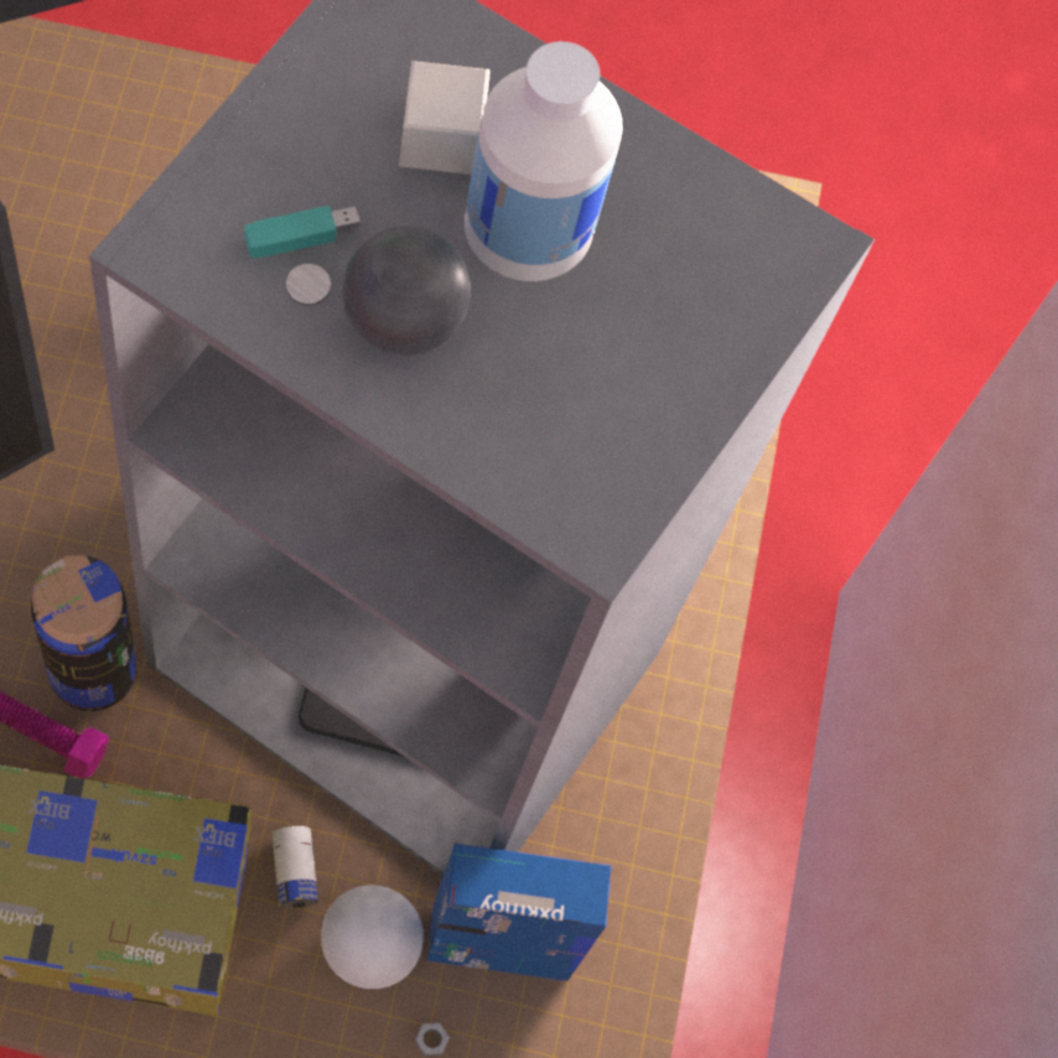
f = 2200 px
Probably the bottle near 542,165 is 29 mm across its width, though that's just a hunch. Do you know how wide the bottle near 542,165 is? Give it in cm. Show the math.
Distance from the camera: about 93.2 cm
Endpoints: (475, 148), (609, 173)
Size in the image = sqrt((609 - 475)^2 + (173 - 148)^2) = 136 px
Actual size = distance from the camera * size in the image / focal length = 93.2 * 136 / 2200 = 5.8 cm
